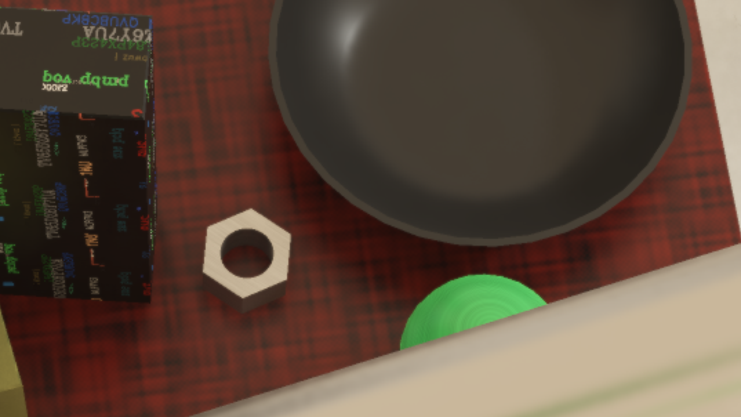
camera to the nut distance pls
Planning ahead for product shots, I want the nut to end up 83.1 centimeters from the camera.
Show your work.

Real span ≈ 3.2 cm
Edges: (204, 256), (288, 265)
Span in the image = √((288 − 204)² + (265 − 256)²) = 84 px
Focal length ≈ 2790 px
Distance = focal length × real span / span in the image = 2790 × 3.2 / 84 = 106.3 cm
